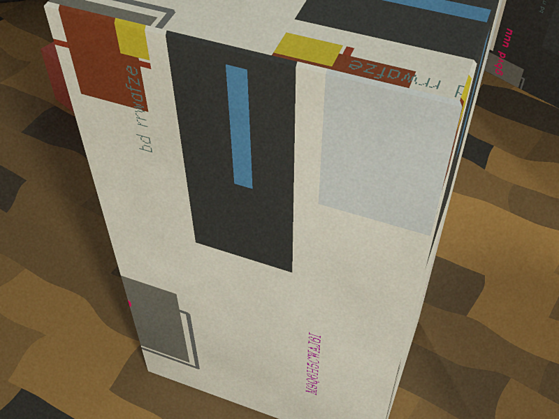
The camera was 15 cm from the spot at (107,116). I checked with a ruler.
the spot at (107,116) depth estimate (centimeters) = 15
